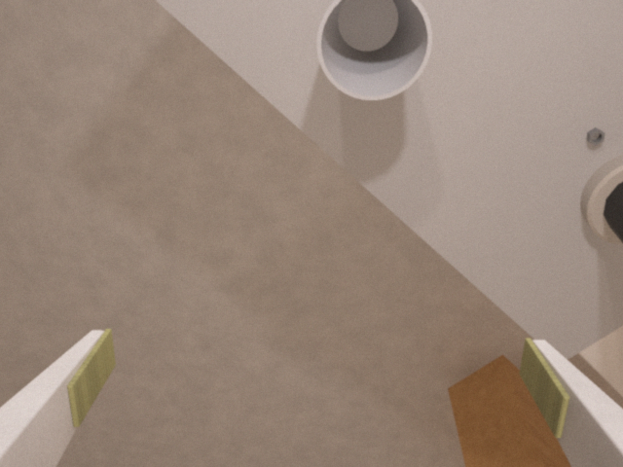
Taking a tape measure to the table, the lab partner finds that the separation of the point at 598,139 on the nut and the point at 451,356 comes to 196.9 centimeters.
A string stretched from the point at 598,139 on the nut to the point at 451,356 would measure 196.9 centimeters.
